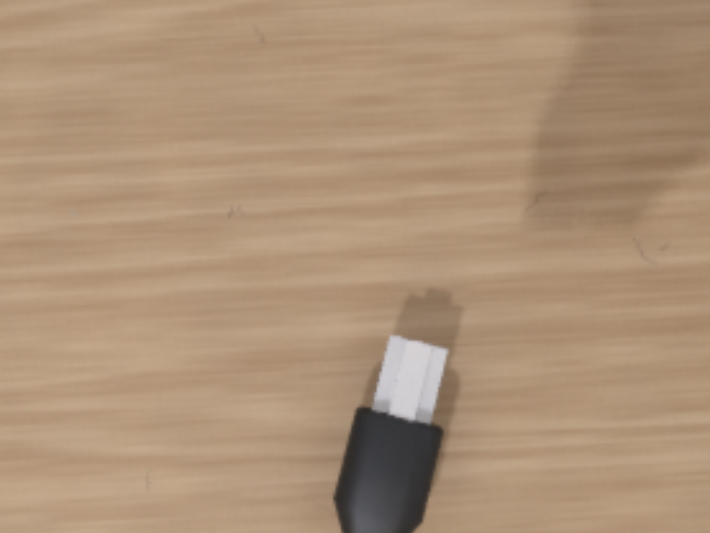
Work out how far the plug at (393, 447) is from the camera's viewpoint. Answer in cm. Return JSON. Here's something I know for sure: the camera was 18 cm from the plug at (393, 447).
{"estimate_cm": 18}
